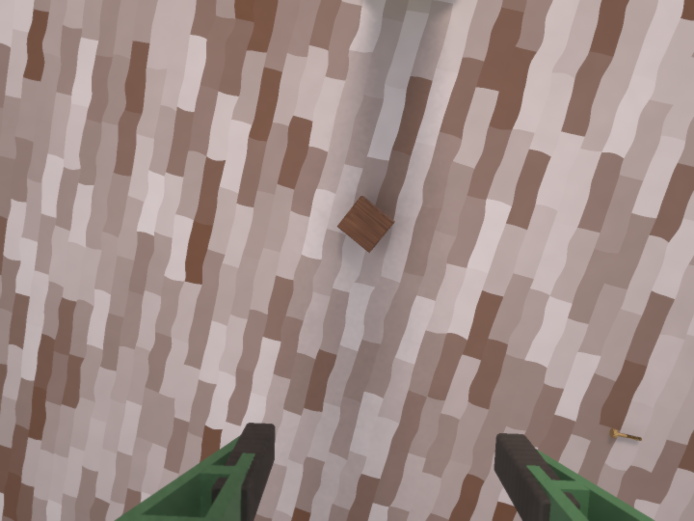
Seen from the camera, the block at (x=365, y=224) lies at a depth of 33.3 cm.
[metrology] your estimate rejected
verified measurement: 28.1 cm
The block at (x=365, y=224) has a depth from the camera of 28.1 cm.
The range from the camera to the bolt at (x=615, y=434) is 28.5 cm.
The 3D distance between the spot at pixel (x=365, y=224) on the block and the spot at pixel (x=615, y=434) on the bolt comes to 22.1 cm.
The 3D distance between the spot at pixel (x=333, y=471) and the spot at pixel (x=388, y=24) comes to 32.7 cm.
